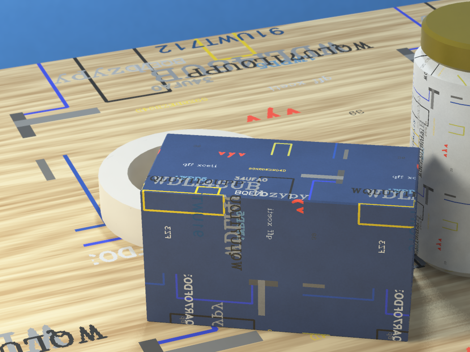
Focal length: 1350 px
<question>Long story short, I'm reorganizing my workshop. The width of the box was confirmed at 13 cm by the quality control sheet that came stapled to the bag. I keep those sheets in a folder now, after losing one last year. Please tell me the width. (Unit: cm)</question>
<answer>13 cm.</answer>
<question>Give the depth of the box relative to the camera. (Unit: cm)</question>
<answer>About 64 cm.</answer>
